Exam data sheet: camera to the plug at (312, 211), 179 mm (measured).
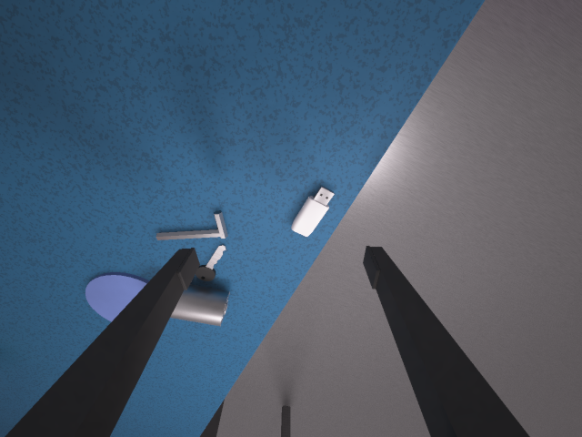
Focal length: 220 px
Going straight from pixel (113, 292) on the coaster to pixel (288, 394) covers 2325 mm.
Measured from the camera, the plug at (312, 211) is 179 mm away.
